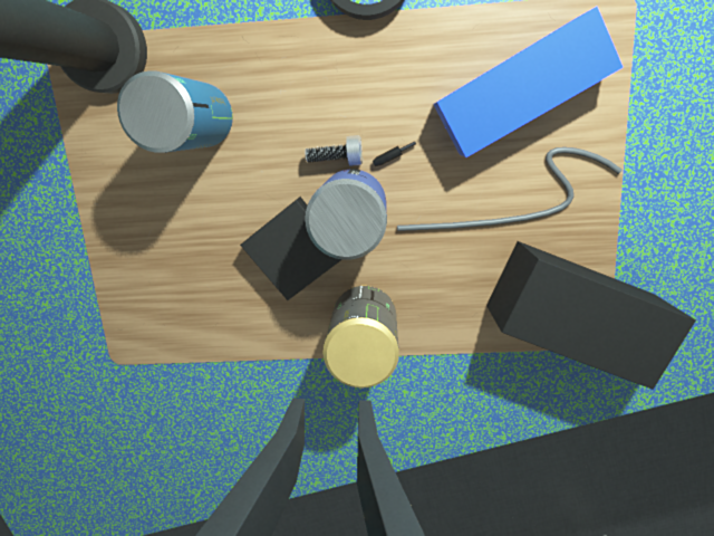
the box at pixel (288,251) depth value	543 millimetres
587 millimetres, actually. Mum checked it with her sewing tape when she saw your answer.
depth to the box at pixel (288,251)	587 millimetres
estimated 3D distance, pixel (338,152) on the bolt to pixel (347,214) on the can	112 millimetres
